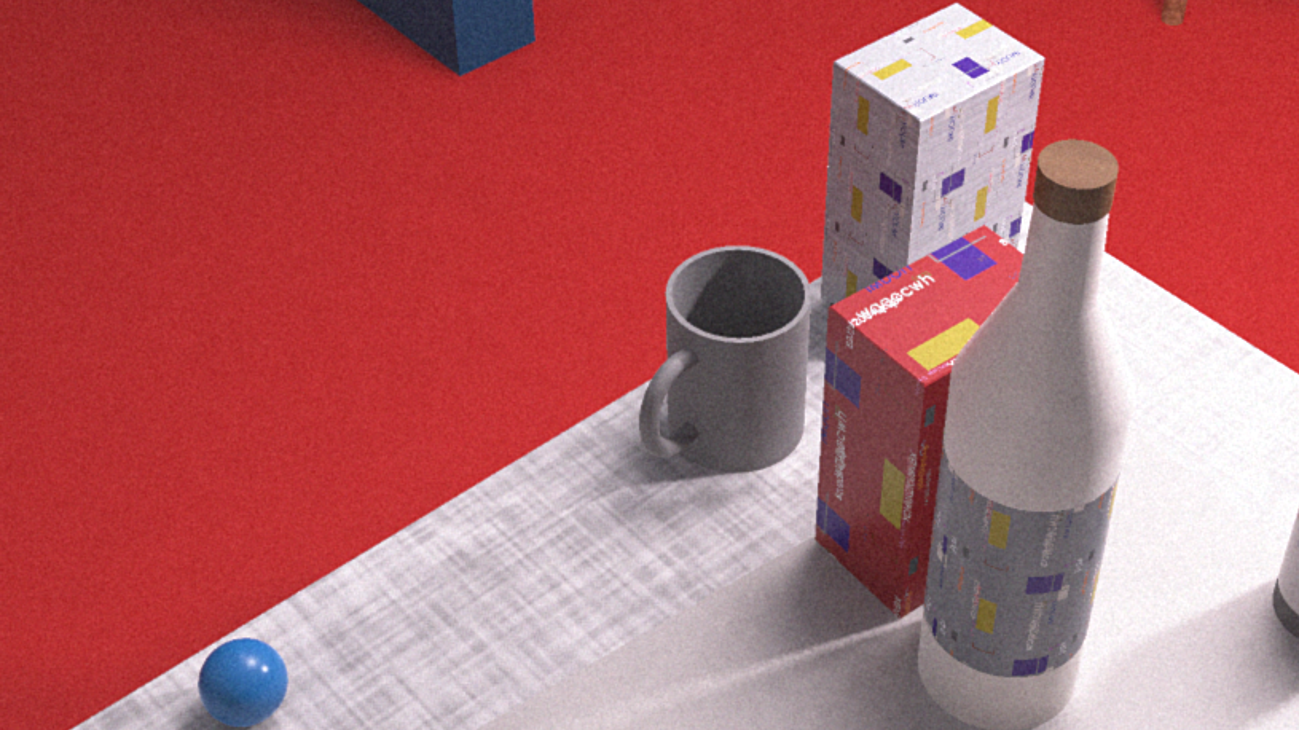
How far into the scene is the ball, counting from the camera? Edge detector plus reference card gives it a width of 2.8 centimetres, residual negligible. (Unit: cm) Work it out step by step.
Real span = 2.8 cm, as given
Edge pixels: (198, 682), (287, 682)
Span in the image = 287 - 198 = 89 px
Focal length ≈ 1980 px
Distance from the camera = focal length * real span / span in the image = 1980 * 2.8 / 89 = 62.3 cm
